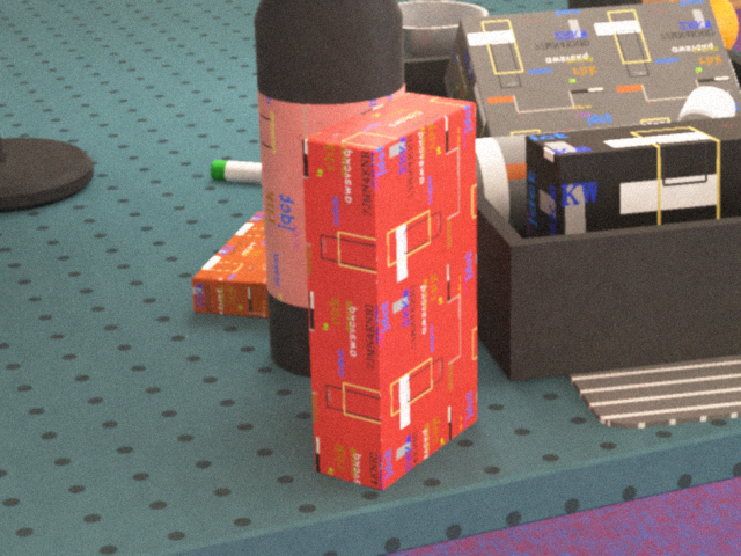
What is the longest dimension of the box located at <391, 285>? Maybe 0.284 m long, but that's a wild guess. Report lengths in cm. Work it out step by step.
Depth ~ 84.9 cm
Endpoints: (388, 101), (391, 483)
Apparent size = sqrt((391 - 388)**2 + (483 - 101)**2) = 382 px
Focal length ~ 1820 px
Real size = depth * apparent size / focal length = 84.9 * 382 / 1820 = 17.8 cm
